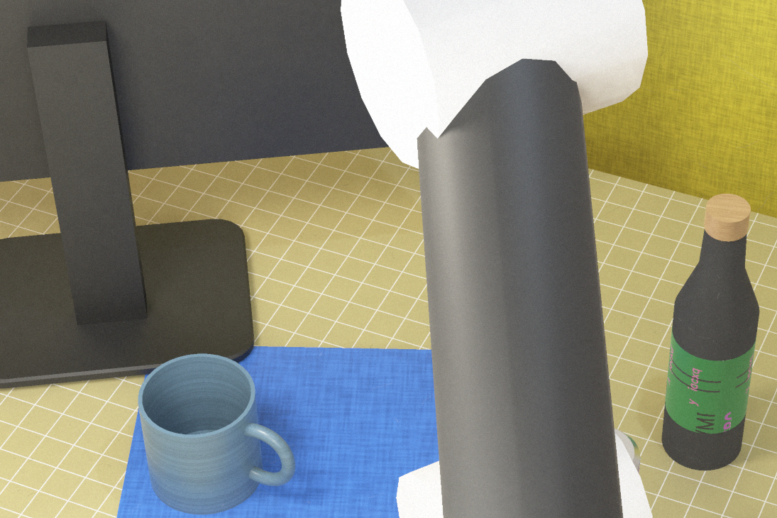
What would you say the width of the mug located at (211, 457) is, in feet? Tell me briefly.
Just about 0.3 feet.
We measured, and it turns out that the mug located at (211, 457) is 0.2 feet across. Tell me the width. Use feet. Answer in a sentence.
You said it's 0.2 feet.
